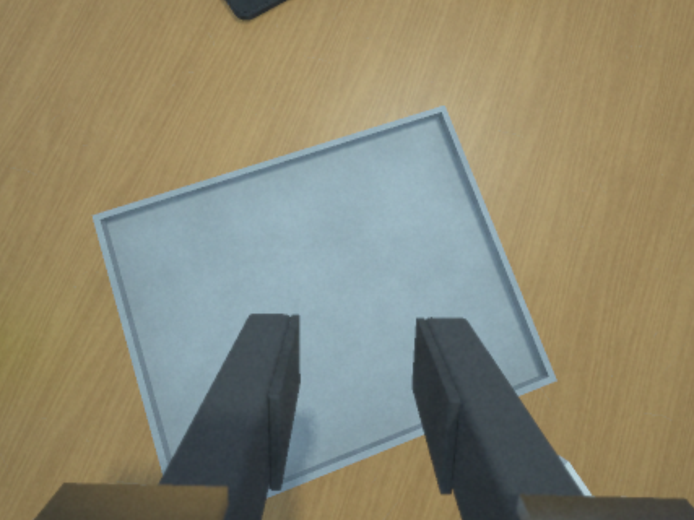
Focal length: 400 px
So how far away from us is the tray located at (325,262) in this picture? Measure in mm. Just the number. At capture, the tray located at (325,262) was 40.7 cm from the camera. 407
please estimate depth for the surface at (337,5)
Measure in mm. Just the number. 436
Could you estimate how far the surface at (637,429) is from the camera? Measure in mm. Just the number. 422
